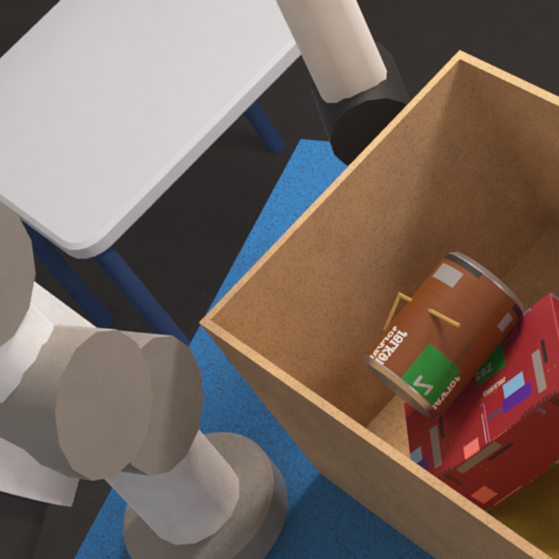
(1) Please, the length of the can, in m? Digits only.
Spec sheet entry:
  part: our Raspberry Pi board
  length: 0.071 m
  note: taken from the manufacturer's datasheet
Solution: 0.12
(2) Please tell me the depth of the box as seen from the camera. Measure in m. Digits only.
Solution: 1.48
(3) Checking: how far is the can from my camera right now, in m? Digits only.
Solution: 1.49
